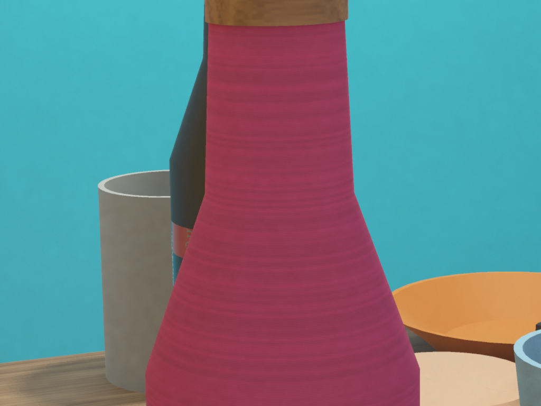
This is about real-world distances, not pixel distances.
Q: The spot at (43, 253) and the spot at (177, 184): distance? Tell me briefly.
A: ~57 centimetres
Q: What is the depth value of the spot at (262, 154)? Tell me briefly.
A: That's 31.7 centimetres.
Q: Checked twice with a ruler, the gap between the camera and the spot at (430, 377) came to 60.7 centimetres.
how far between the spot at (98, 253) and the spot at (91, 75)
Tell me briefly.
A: Straight line: 12.1 centimetres.
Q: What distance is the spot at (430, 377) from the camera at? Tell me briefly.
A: It's 60.7 centimetres.
